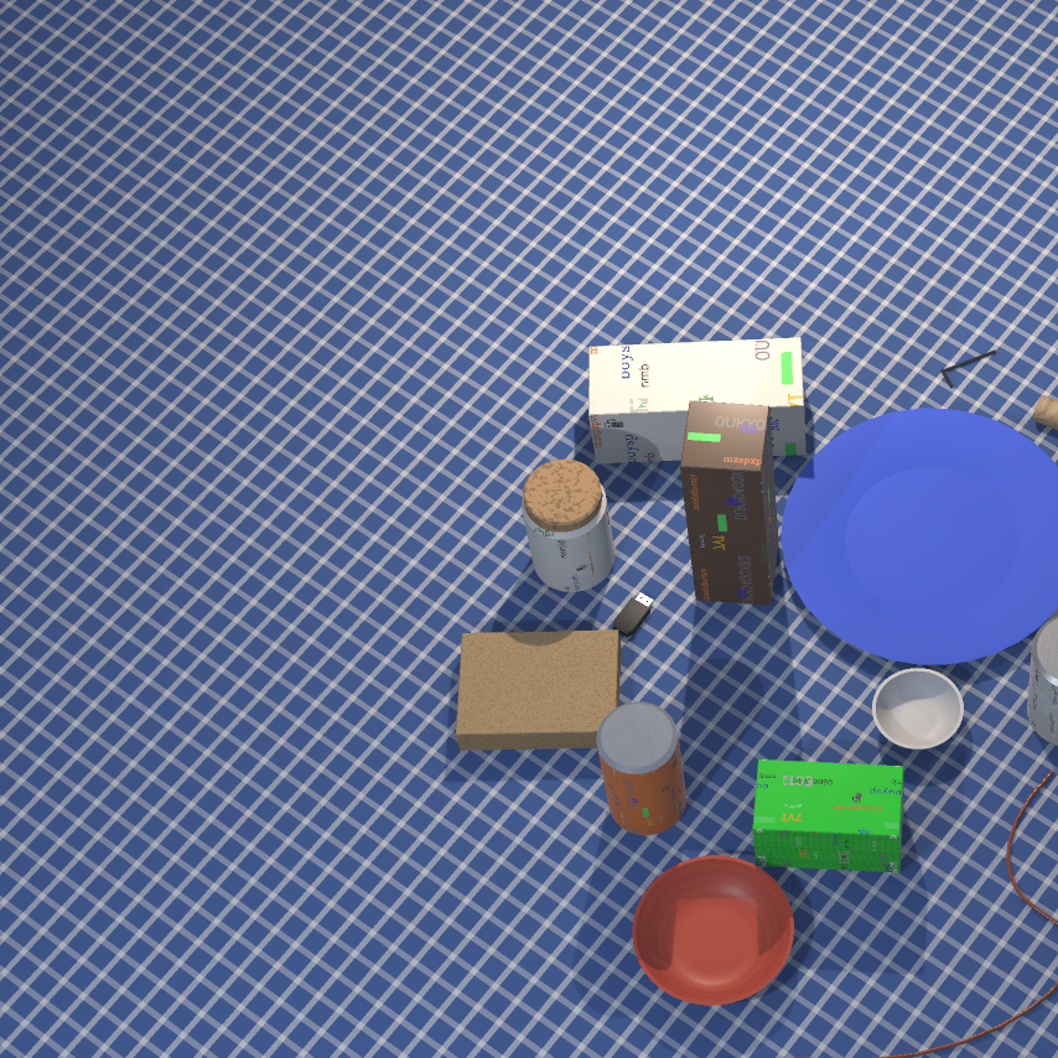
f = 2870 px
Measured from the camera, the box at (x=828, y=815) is 7.7 ft away.
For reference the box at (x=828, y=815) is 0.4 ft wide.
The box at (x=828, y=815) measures 0.4 ft across.
